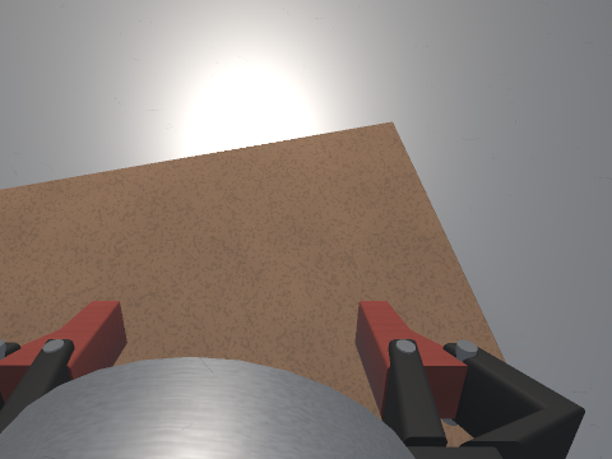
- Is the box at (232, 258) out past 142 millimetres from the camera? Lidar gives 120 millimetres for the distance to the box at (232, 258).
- No.
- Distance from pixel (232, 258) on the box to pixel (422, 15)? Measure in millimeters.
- 215 millimetres.
